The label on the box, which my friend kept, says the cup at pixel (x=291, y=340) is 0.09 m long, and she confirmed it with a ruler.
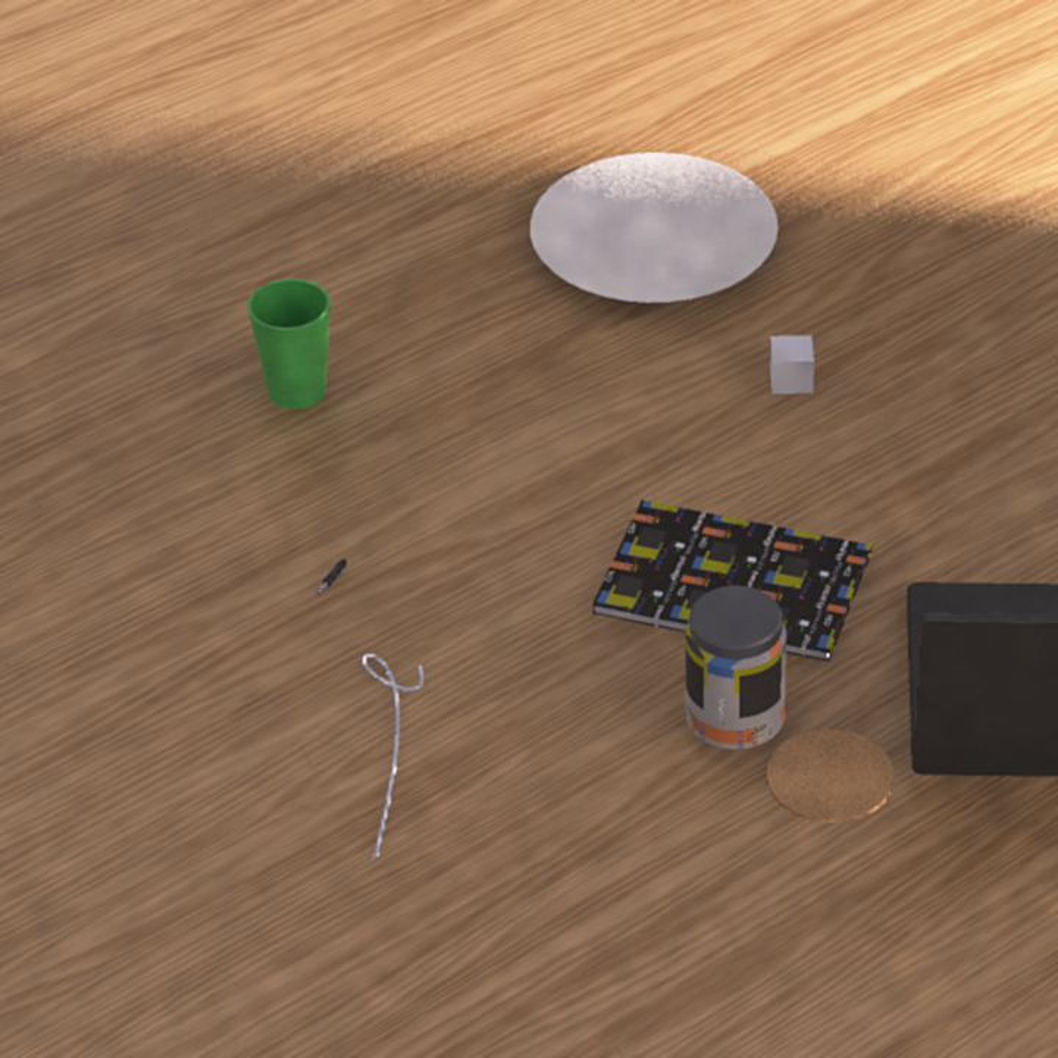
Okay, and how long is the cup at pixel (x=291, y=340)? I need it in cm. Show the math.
True span = 9.0 cm (as stated)
There's nothing to calculate: the length is 9.0 cm.
